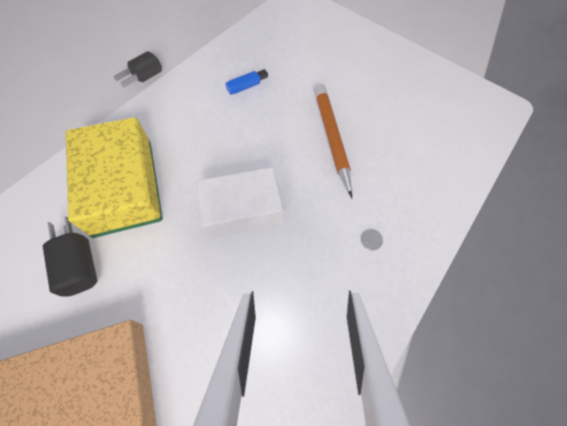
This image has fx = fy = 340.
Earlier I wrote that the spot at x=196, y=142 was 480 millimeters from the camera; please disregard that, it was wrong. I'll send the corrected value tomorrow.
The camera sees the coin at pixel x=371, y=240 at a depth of 302 millimeters.
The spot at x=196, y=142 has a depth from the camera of 352 millimeters.
